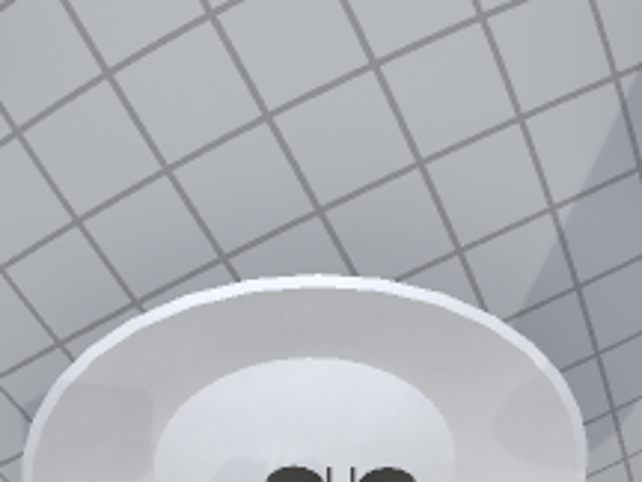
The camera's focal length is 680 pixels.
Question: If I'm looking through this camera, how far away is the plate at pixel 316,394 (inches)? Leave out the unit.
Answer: 7.2

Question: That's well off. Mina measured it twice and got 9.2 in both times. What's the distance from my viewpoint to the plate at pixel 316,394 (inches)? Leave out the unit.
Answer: 9.2

